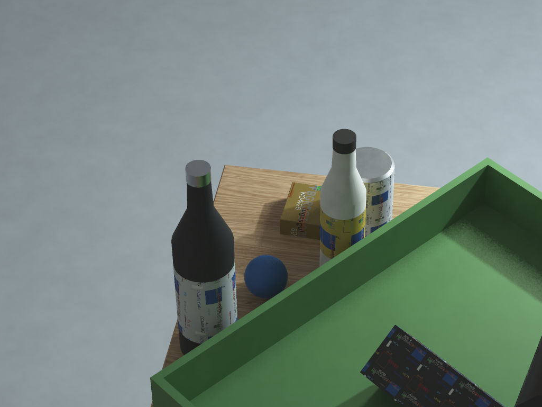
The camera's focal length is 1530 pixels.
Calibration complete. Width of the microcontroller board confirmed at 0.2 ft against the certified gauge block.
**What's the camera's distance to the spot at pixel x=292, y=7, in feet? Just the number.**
11.9

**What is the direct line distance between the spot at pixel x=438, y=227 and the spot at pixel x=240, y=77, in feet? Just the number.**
4.5

